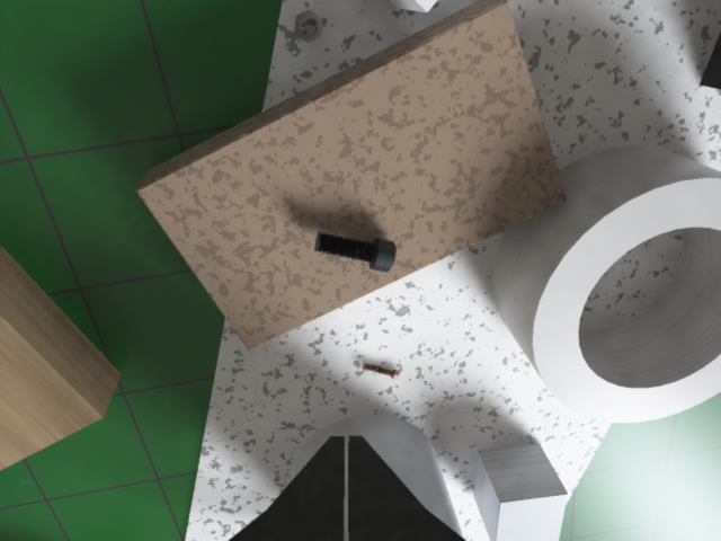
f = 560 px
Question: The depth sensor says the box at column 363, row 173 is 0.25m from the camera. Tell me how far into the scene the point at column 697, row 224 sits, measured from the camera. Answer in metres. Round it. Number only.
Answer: 0.25

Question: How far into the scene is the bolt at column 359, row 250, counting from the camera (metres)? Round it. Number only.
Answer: 0.25

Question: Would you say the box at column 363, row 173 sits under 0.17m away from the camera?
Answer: Nope.

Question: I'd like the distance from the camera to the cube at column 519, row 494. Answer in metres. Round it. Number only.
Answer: 0.35

